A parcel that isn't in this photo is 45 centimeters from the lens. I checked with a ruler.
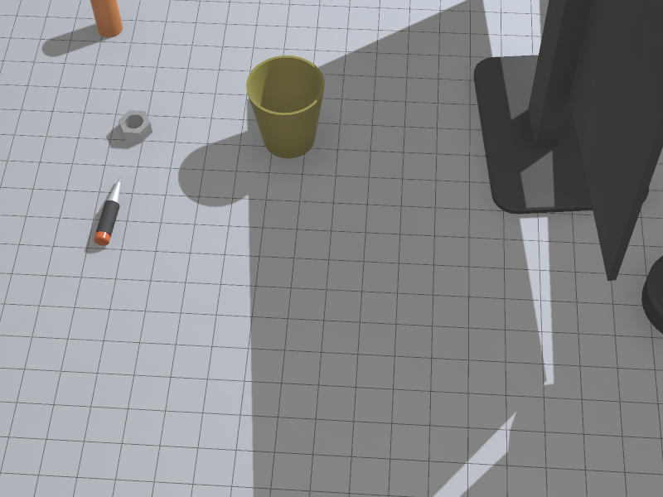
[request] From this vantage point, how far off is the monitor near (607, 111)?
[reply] About 110.6 centimeters from the camera.
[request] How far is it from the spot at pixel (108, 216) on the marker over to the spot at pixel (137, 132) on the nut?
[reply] Somewhere around 11.6 centimeters.
